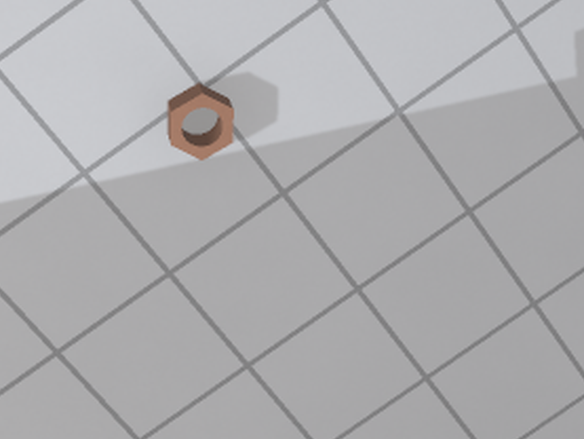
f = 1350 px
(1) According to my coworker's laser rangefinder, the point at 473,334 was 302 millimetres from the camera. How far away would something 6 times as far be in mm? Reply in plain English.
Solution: That would be 1812 millimetres.
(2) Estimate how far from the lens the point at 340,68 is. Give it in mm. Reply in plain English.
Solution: Depth: 268 millimetres.
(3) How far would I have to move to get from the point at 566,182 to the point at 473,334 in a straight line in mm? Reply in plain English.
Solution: I get 40 millimetres.
